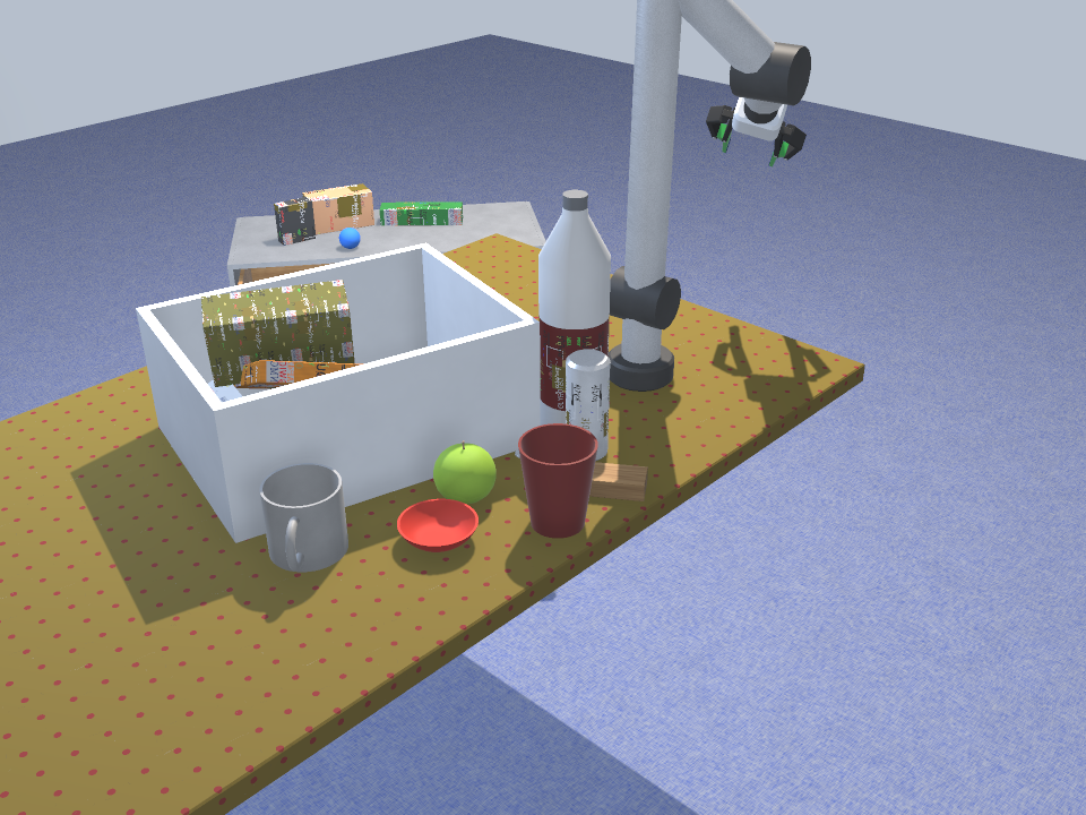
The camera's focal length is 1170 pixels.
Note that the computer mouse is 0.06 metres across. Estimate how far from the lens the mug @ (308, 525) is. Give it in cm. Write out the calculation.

True size ~ 8.2 cm
Edge pixels: (265, 521), (344, 513)
Size in the image = sqrt((344 - 265)**2 + (521 - 513)**2) = 79 px
Depth = focal length * true size / size in the image = 1170 * 8.2 / 79 = 121.4 cm
